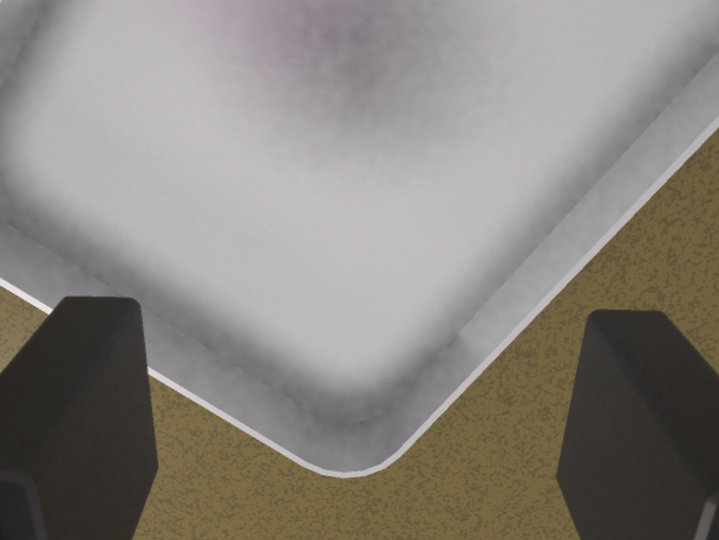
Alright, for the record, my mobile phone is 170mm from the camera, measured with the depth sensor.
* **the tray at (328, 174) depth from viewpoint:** 197mm
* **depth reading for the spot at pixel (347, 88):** 187mm
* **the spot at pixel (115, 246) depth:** 206mm
